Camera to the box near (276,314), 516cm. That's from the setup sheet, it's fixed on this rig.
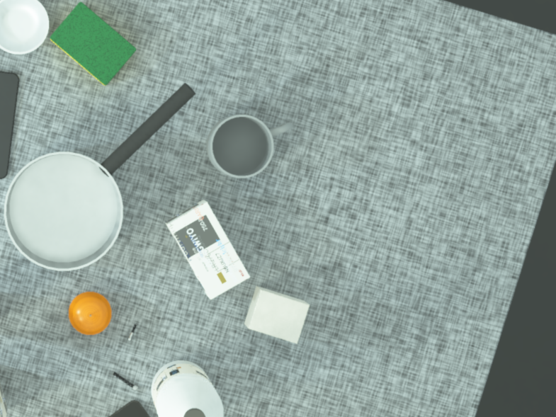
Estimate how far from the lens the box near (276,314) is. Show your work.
Distance from the camera = 516.0 cm (your figure)
So the depth is 516.0 cm.
